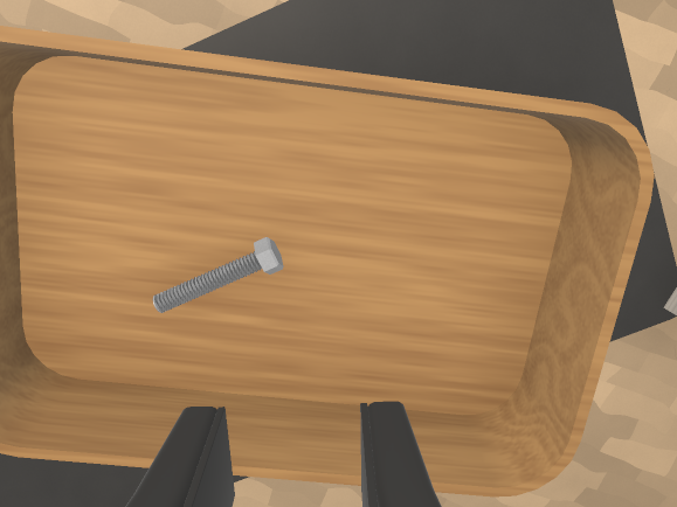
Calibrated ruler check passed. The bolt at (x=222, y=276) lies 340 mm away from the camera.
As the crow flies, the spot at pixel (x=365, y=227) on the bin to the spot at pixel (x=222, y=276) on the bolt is 101 mm.
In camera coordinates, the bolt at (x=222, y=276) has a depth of 340 mm.
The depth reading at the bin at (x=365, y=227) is 350 mm.
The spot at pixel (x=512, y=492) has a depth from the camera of 321 mm.
